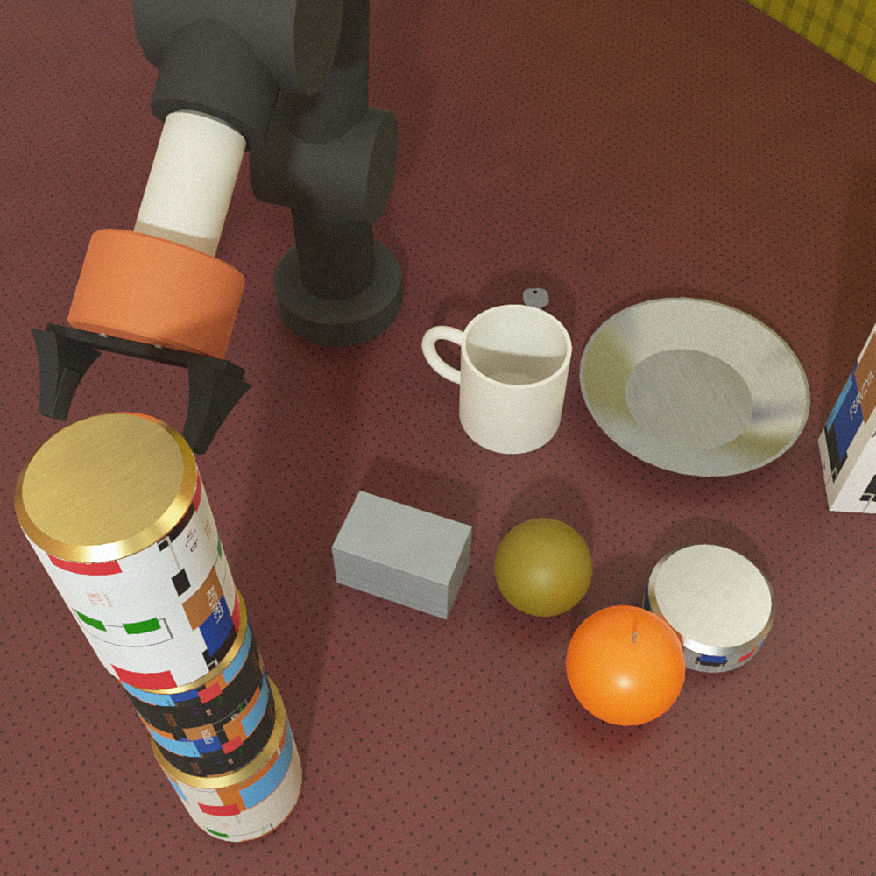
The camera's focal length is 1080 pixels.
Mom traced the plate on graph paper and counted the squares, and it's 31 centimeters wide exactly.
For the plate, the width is 31 centimeters.
